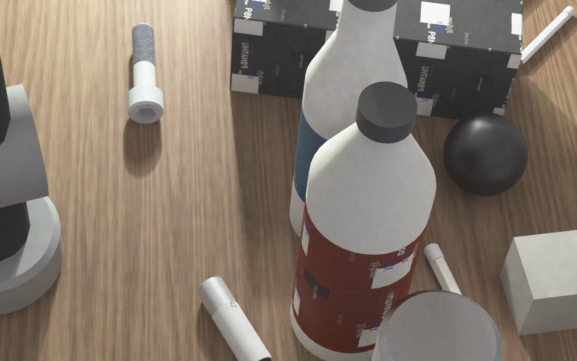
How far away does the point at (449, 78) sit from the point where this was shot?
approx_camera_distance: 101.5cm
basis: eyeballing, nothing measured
about 89.6cm
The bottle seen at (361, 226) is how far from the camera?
about 68.9cm
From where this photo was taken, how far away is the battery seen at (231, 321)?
about 80.3cm
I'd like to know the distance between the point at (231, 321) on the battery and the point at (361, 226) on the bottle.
about 14.9cm
